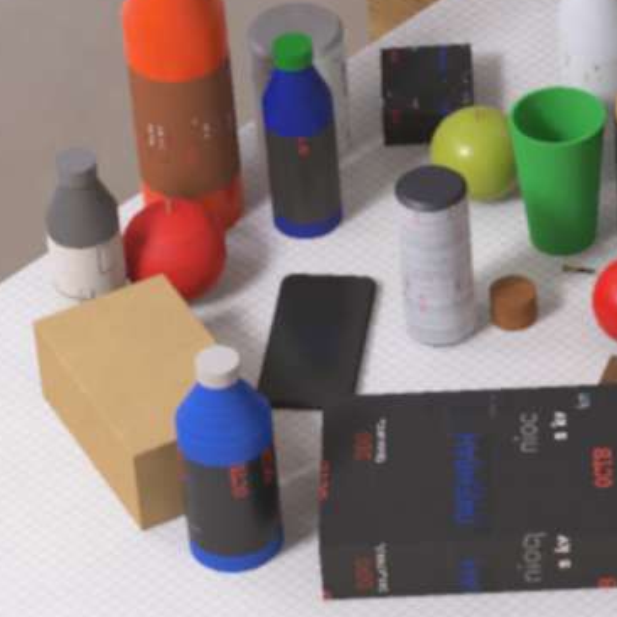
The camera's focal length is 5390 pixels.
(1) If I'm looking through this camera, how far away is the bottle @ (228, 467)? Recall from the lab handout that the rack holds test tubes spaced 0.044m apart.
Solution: Somewhere near 3.69m.
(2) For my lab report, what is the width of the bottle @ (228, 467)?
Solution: 0.07m
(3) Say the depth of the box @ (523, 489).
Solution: Its depth is about 3.74m.
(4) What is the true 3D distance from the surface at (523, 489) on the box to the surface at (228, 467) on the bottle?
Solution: roughly 0.21m
